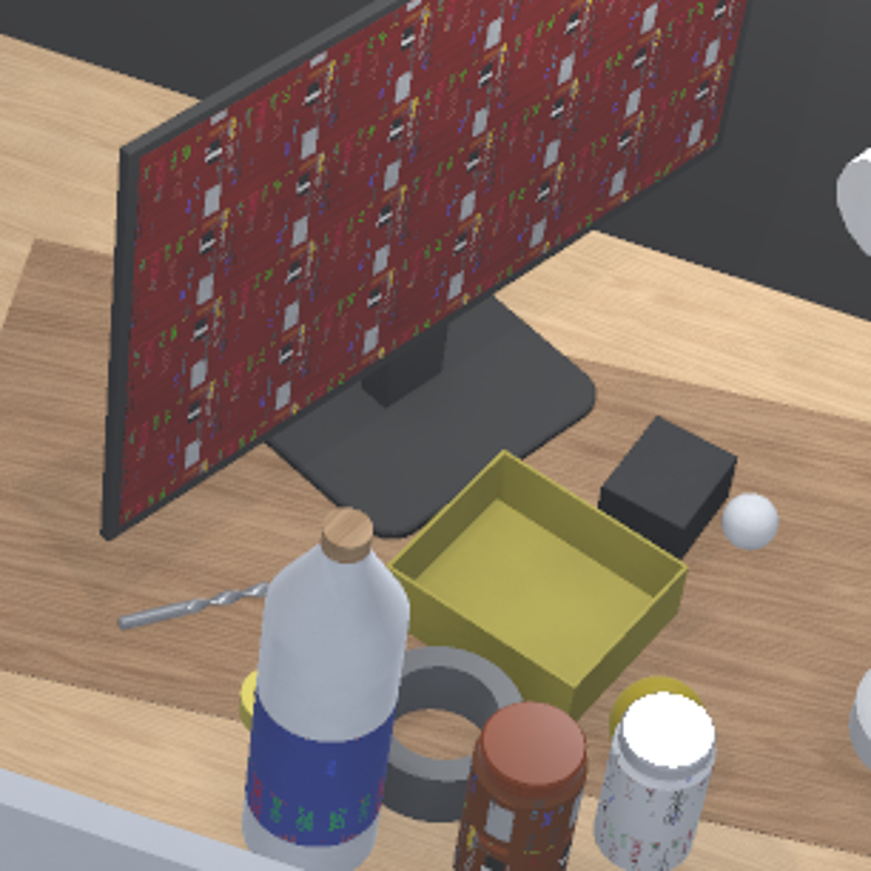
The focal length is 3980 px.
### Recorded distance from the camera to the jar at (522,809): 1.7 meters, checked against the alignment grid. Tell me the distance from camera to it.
1.7 meters

